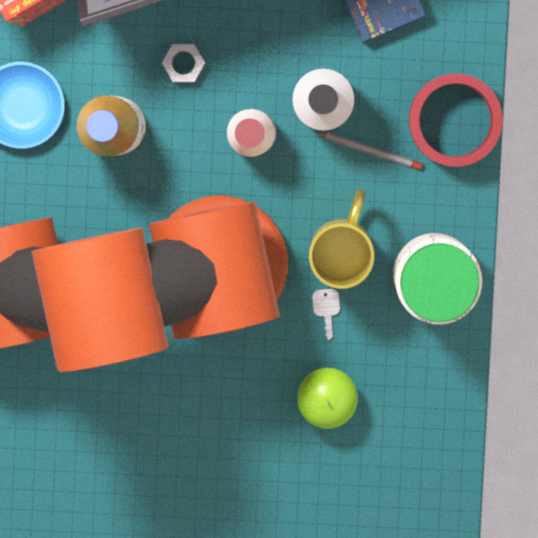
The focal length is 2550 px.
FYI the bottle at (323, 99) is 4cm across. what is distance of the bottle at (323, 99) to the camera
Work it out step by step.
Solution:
Physical size: about 4.0 cm (as stated)
Edge pixels: (293, 99), (353, 99)
Size in the image = 353 - 293 = 60 px
Depth = focal length * physical size / size in the image = 2550 * 4.0 / 60 = 170.0 cm
